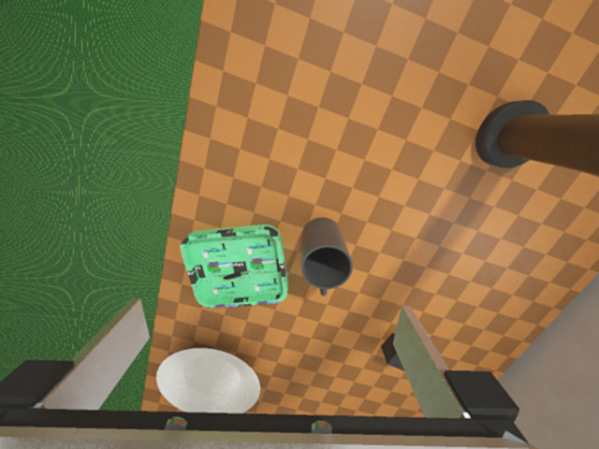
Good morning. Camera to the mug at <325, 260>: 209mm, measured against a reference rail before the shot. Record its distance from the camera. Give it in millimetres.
209mm
